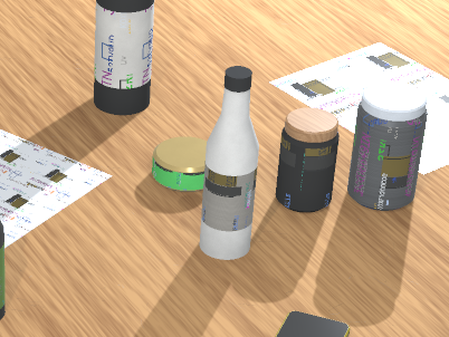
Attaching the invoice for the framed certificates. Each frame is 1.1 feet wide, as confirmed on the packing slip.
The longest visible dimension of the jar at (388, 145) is 0.5 feet.
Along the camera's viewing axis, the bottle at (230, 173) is 6.3 feet out.
